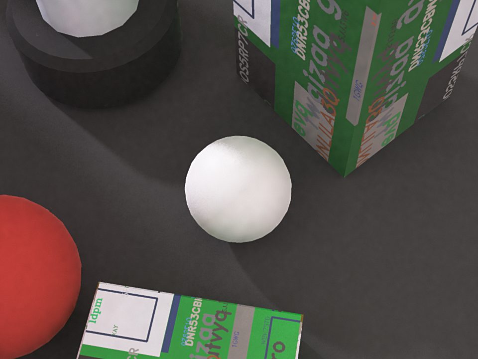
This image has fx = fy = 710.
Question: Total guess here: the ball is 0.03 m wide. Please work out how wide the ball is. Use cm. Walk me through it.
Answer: Distance ≈ 27.9 cm
Edges: (200, 151), (275, 226)
Apparent span = sqrt((275 - 200)^2 + (226 - 151)^2) = 106 px
Real span = distance * apparent span / focal length = 27.9 * 106 / 710 = 4.2 cm
